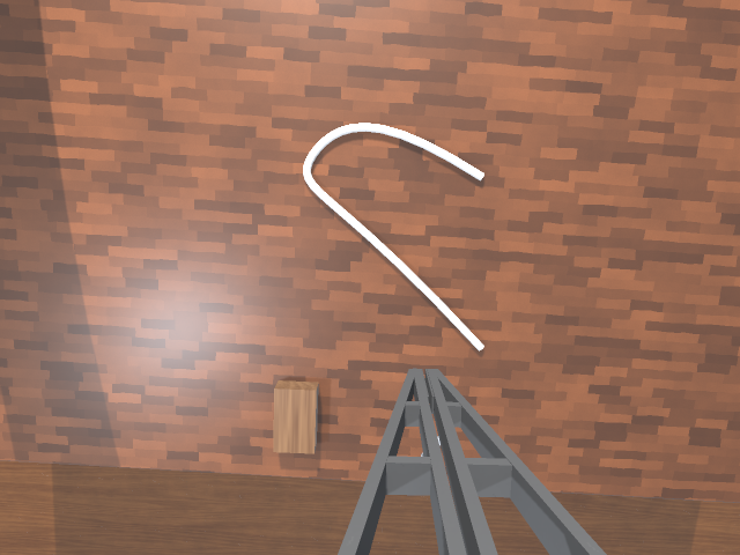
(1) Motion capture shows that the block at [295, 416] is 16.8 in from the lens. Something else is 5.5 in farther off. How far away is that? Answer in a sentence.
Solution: That comes to 22.3 in.
